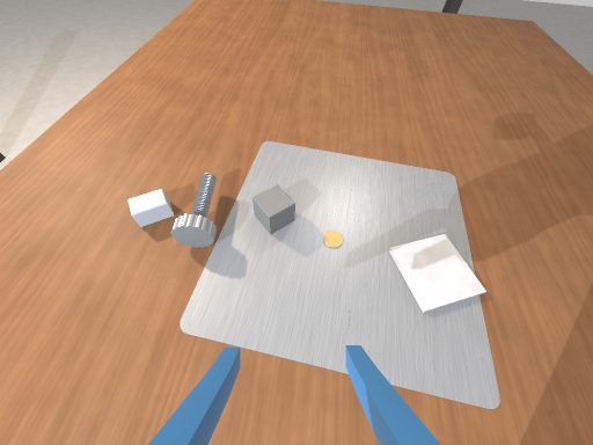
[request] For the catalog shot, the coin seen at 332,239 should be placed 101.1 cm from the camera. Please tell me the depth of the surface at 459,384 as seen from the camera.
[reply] 24.8 cm
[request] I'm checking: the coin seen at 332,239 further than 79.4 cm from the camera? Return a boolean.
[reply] false
